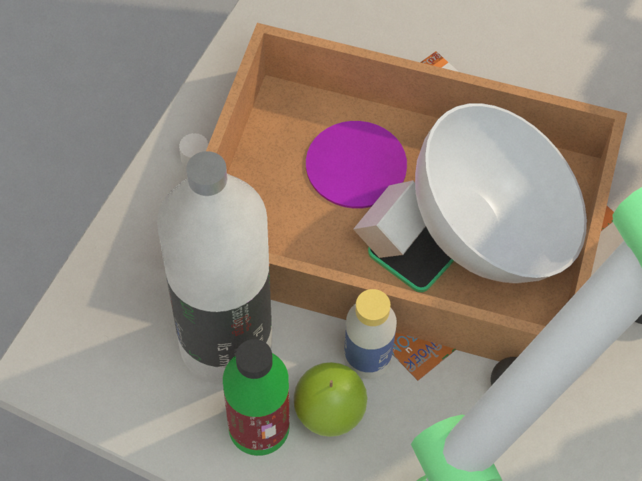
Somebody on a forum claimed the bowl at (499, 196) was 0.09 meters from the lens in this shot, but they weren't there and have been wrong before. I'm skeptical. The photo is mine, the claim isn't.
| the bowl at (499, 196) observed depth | 1.36 meters |
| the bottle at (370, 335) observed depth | 1.21 meters |
